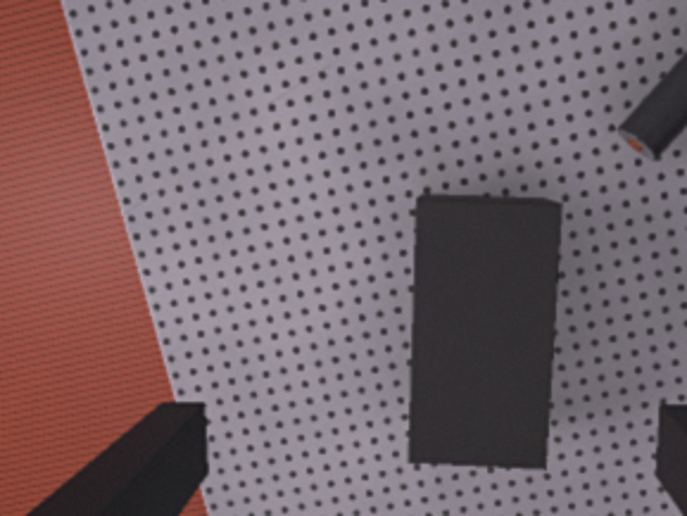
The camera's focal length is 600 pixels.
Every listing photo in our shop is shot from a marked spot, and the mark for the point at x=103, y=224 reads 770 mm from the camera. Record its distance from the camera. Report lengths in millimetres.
770 mm.

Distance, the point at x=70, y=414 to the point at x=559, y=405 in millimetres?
759 mm.

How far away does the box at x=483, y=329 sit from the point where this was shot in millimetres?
166 mm.

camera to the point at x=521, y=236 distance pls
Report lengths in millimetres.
160 mm.

